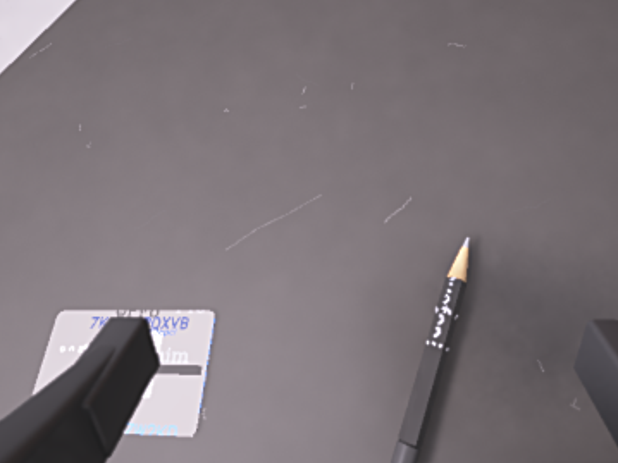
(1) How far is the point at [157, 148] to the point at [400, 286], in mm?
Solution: Around 167 millimeters.
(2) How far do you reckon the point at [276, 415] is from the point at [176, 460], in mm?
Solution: Around 46 millimeters.
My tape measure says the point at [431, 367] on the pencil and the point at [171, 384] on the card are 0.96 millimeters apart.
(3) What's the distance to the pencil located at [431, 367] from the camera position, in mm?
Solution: Around 174 millimeters.
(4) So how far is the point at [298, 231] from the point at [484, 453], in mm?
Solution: Around 126 millimeters.
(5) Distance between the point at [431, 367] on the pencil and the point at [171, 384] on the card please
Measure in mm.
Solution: 0.96 millimeters can't be right. It looks like about 118 millimeters.
